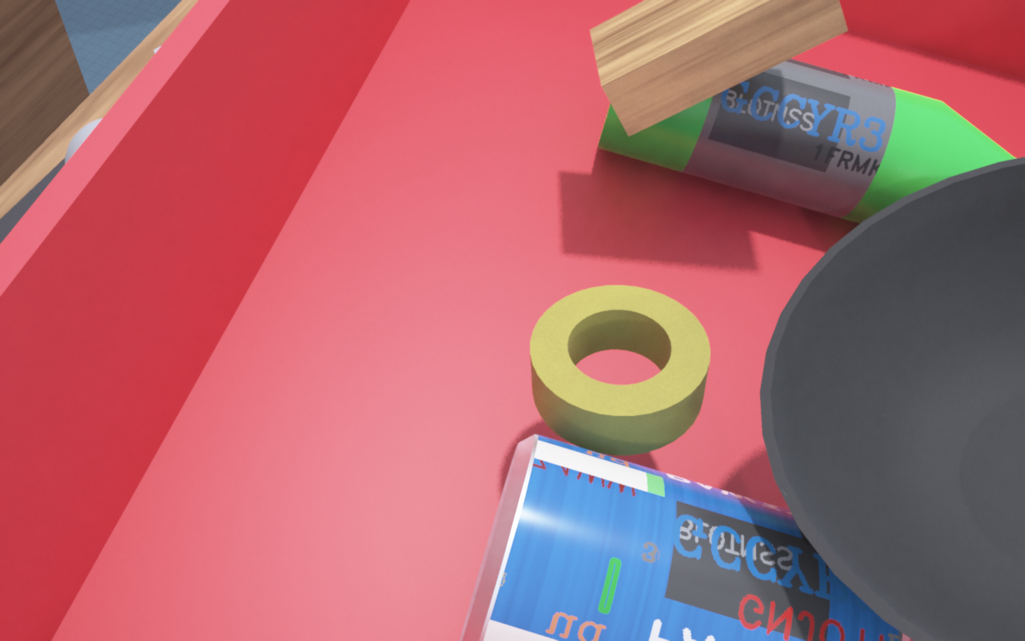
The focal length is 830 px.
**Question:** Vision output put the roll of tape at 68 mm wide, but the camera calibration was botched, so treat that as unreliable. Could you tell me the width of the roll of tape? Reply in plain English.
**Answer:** 53 mm, roughly.

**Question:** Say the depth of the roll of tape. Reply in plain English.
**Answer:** 241 mm.

